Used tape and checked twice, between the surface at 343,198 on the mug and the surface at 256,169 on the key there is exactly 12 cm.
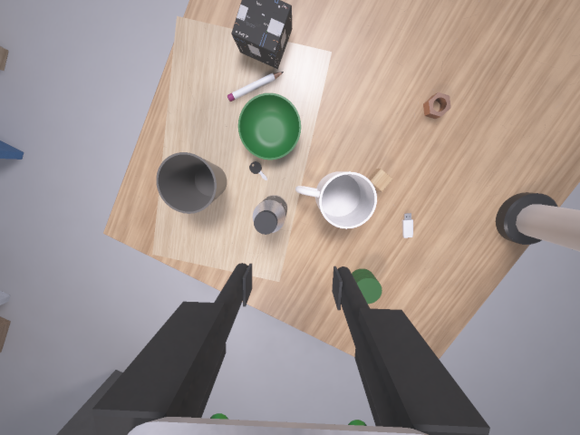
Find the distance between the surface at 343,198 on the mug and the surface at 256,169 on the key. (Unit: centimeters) 12 cm.
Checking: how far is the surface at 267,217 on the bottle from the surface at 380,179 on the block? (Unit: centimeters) 15.1 cm.
